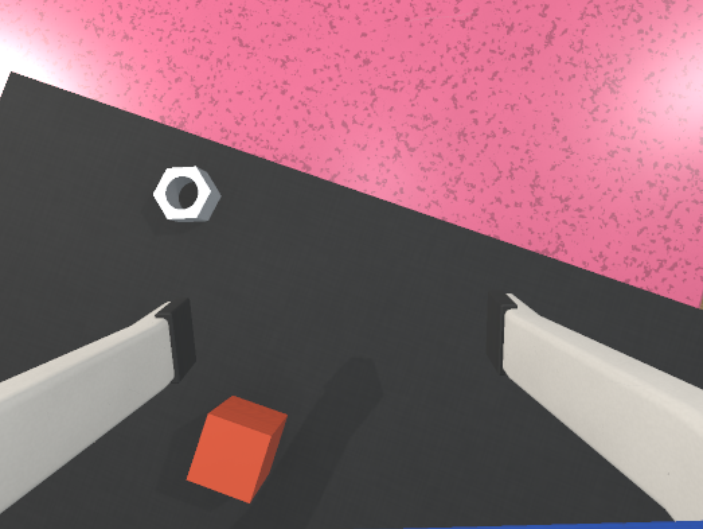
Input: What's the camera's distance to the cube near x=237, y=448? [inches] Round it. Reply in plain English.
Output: Along the camera's viewing axis, the cube near x=237, y=448 is 8in out.
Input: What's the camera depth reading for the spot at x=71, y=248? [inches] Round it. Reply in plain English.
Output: The distance from the camera to the spot at x=71, y=248 is 10in.
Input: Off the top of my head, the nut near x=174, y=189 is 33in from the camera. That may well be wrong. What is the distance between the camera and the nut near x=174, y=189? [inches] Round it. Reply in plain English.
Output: The nut near x=174, y=189 sits 9in from the camera.
